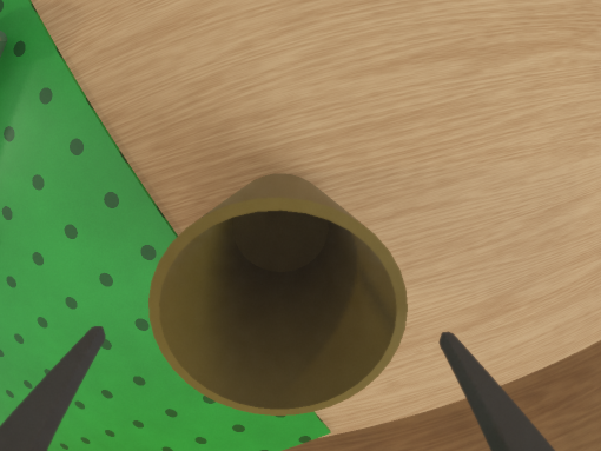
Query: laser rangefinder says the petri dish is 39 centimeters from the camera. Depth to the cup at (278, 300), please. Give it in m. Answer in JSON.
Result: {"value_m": 0.152}
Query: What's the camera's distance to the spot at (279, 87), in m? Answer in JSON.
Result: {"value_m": 0.148}
